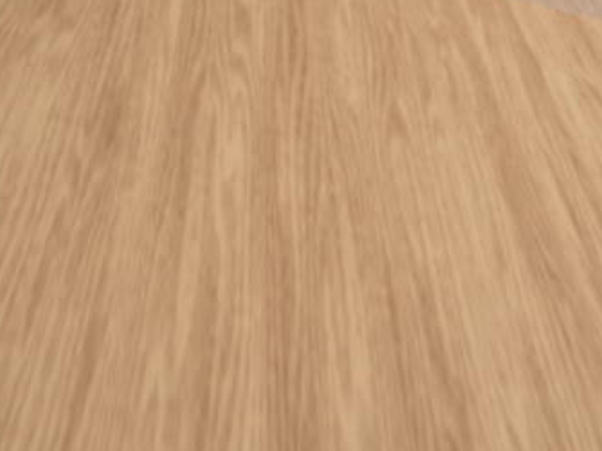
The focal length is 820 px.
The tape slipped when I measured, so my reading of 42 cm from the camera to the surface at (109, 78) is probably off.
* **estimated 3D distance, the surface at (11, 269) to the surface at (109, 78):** 16.8 cm.
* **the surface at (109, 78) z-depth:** 48.4 cm.
